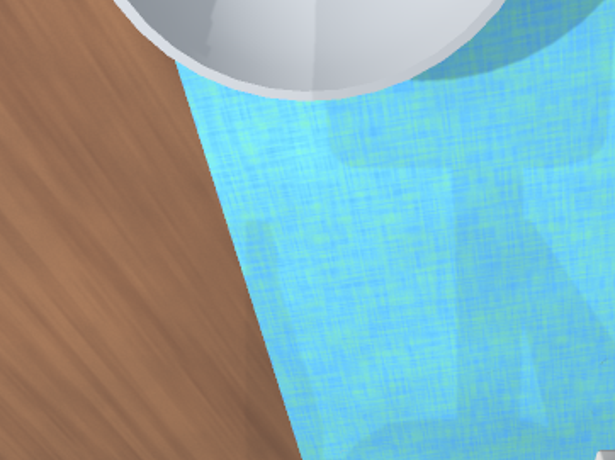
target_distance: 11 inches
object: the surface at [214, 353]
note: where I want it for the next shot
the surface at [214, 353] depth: 13.6 inches
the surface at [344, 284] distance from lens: 12.6 inches
